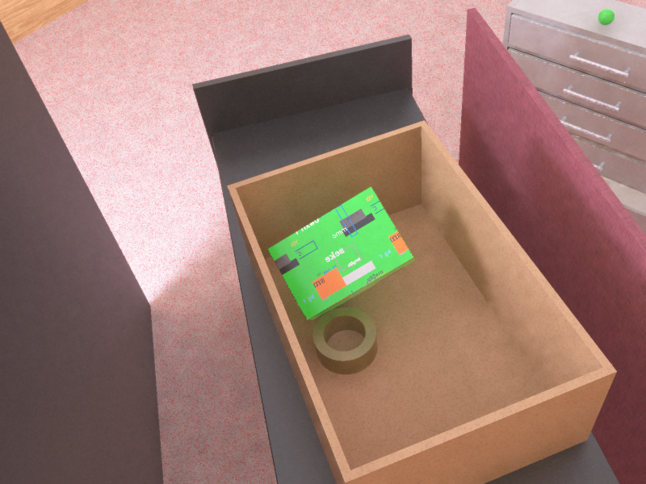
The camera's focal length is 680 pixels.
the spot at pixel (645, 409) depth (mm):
1235
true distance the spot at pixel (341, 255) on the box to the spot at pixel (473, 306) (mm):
285
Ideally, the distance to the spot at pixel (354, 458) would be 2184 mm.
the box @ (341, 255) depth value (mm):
1188
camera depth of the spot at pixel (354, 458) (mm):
1109
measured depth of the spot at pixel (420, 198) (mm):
1448
